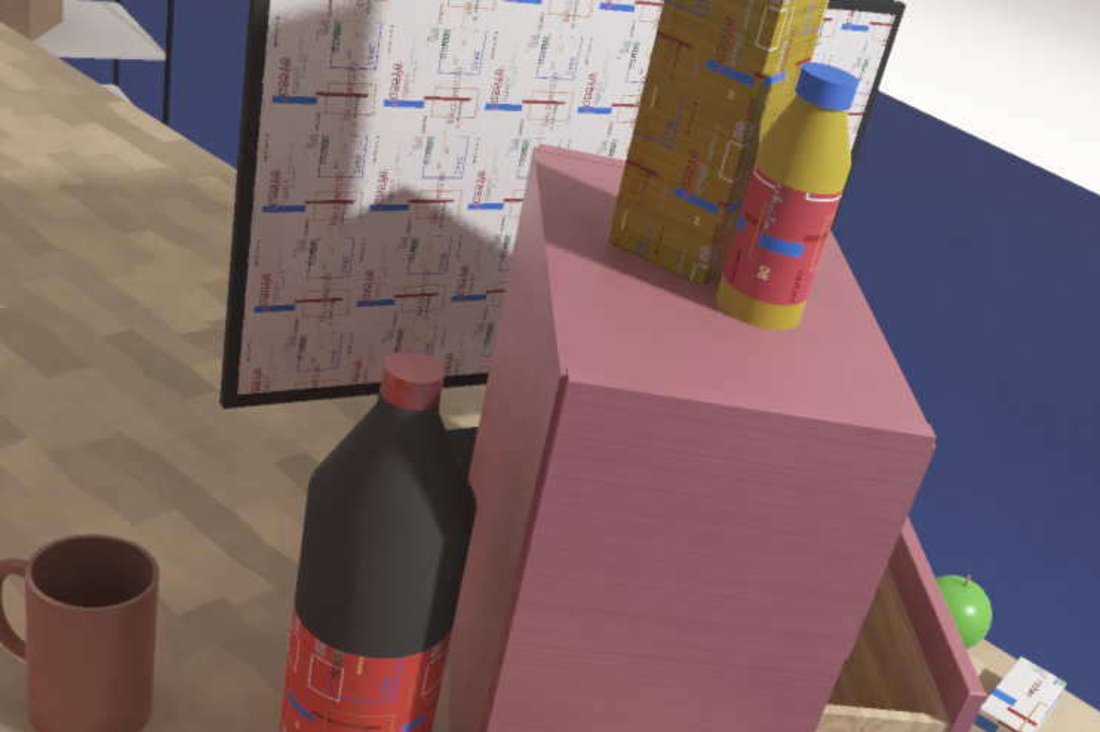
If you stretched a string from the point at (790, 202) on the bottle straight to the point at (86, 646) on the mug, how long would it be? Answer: 471 mm
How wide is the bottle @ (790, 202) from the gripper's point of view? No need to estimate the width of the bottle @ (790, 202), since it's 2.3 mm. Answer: It looks closer to 46 mm, so I'd double-check that 2.3 mm.
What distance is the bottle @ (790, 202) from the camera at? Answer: 725 mm
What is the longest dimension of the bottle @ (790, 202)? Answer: 138 mm
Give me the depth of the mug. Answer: 809 mm
